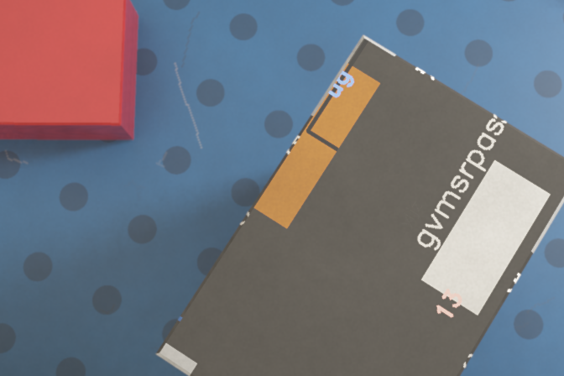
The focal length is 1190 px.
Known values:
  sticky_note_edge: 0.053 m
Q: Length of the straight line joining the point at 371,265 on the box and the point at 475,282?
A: approx. 0.026 m
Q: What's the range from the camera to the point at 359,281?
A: approx. 0.295 m
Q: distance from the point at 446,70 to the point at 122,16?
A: approx. 0.13 m
